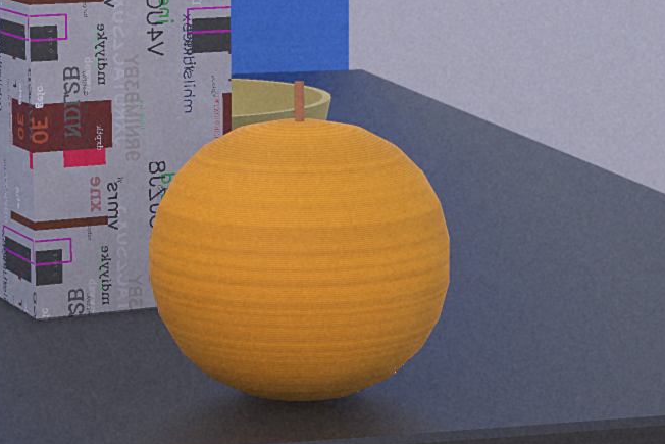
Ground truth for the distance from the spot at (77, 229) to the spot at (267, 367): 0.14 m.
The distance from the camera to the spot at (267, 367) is 0.611 m.
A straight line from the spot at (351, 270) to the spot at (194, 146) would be 0.155 m long.
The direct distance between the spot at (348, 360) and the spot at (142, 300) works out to 0.148 m.
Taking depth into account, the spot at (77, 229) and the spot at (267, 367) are 0.14 m apart.
